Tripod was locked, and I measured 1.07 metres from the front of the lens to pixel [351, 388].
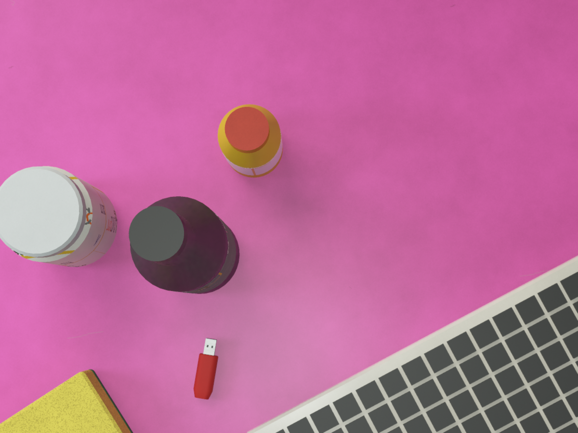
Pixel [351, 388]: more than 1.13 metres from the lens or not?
No
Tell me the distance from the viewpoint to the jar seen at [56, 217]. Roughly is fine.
0.95 metres
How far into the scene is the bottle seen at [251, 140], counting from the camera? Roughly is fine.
0.98 metres
